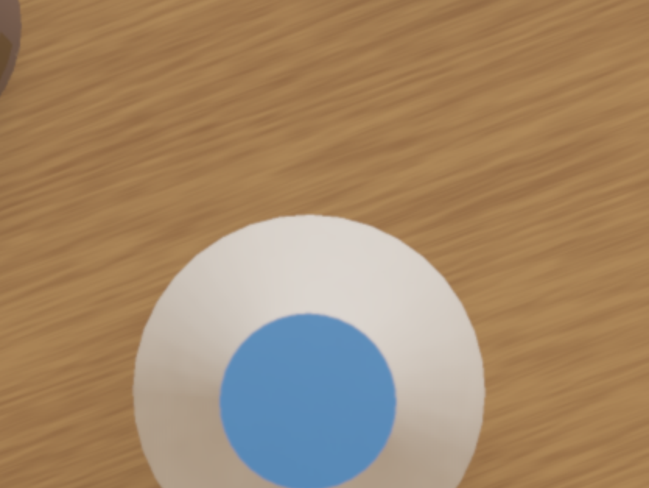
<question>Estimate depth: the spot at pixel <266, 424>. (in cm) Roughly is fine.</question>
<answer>About 41 cm</answer>
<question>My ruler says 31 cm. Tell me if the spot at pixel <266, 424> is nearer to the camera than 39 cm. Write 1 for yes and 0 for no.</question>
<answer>1</answer>
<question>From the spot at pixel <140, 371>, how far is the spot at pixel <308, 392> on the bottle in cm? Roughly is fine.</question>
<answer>About 9 cm</answer>
